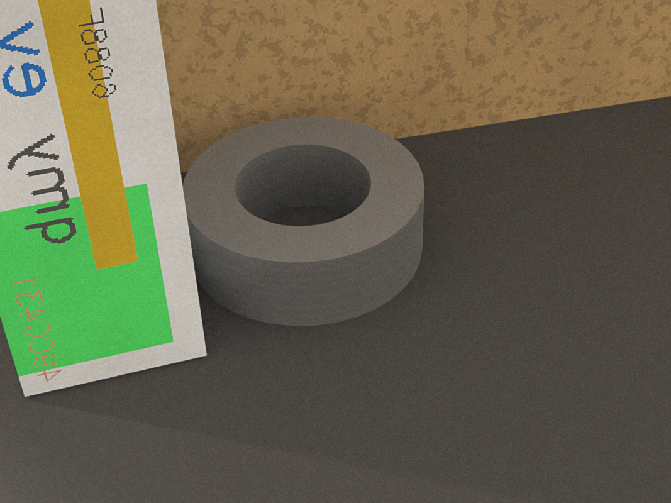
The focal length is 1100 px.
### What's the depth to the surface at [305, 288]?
24.1 cm from the camera.

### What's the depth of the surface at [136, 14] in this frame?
It's roughly 18.7 cm from the lens.

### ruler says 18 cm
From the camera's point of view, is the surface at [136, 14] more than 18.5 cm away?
no

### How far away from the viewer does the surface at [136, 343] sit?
22.5 cm from the camera.

